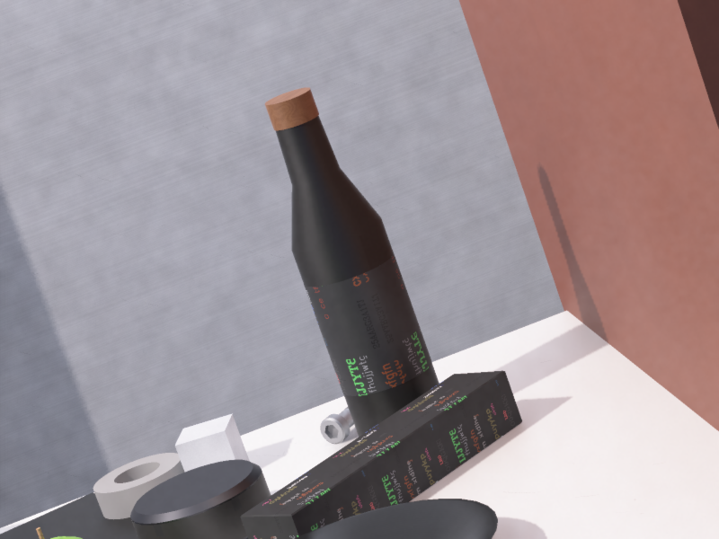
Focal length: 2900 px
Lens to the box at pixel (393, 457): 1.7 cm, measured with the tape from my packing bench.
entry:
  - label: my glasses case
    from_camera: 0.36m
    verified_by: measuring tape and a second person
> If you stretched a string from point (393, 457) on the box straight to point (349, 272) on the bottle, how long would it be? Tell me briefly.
About 0.14m apart.
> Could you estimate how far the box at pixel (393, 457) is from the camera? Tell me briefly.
About 1.71m, going by the photo. Is 1.7 cm a typo?
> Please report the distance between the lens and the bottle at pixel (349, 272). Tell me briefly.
1.8m from the camera.
